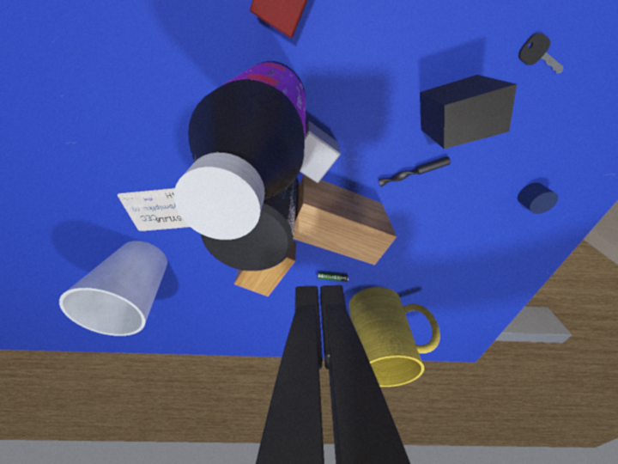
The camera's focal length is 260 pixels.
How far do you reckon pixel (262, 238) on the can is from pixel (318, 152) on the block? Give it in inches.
3.8 in

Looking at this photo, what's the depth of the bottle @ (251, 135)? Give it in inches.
4.3 in

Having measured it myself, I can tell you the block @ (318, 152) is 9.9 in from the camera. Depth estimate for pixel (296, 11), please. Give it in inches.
7.6 in

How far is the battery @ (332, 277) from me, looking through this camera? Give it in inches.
15.5 in

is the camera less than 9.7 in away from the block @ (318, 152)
no

